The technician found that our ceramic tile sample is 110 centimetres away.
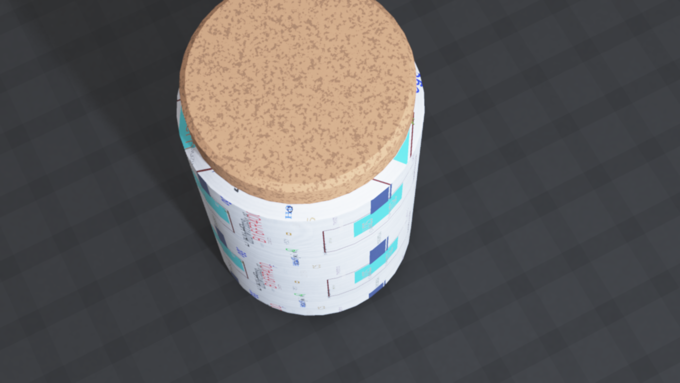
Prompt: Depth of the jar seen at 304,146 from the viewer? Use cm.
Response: 39.2 centimetres

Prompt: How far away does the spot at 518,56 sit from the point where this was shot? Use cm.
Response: 56 centimetres

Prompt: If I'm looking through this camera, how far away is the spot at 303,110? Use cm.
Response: 39.6 centimetres

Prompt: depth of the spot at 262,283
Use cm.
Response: 48.8 centimetres

